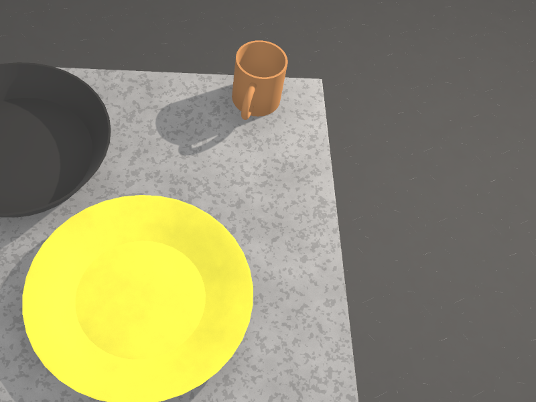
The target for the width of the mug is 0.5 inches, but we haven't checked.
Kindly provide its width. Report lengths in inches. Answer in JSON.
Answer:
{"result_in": 2.6}
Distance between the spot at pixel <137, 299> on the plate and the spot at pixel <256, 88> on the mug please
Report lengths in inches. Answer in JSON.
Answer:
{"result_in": 12.8}
